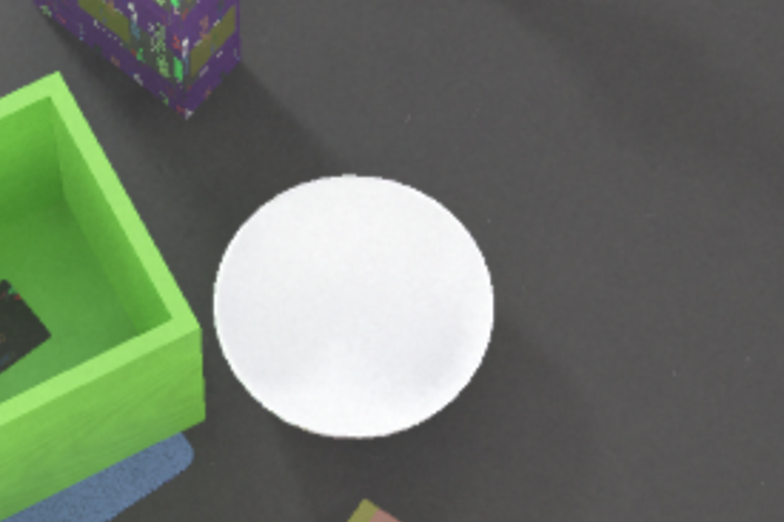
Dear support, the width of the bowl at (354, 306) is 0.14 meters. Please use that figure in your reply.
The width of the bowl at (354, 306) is 0.14 meters.
